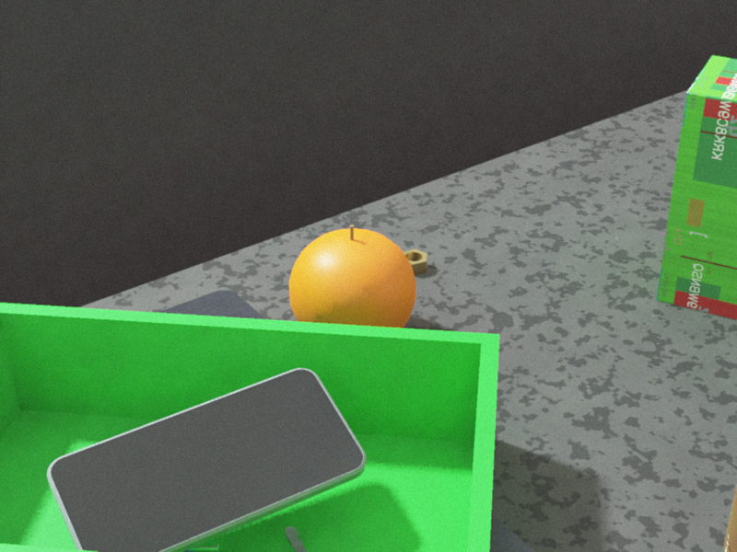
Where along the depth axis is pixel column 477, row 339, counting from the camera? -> Approx. 67.1 cm.
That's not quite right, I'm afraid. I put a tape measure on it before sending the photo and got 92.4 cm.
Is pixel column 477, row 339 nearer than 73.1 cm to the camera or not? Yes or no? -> No.
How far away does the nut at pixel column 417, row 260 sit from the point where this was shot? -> Approx. 121.5 cm.
